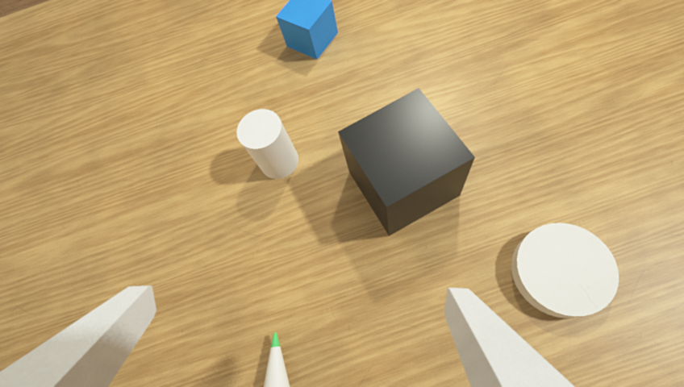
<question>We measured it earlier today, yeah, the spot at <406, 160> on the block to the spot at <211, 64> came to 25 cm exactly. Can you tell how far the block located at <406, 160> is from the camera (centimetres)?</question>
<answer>24.3 cm</answer>
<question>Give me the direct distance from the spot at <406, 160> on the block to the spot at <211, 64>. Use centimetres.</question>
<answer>25 cm</answer>
